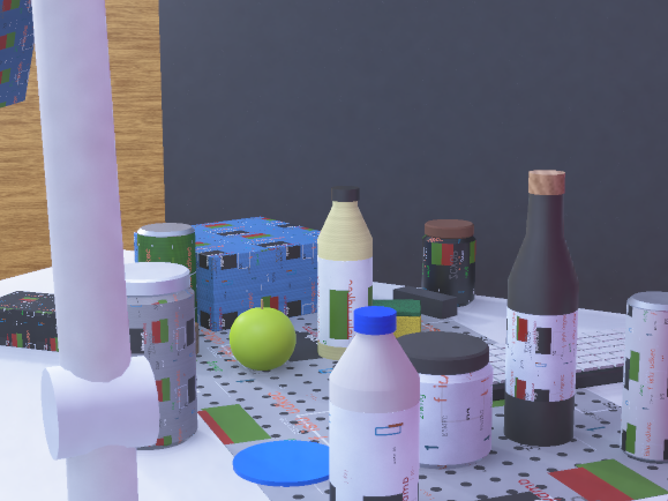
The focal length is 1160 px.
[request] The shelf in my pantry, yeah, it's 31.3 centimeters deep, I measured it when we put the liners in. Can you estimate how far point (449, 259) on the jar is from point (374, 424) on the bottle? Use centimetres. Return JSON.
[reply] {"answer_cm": 66.3}
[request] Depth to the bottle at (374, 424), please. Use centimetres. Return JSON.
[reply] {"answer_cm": 79.9}
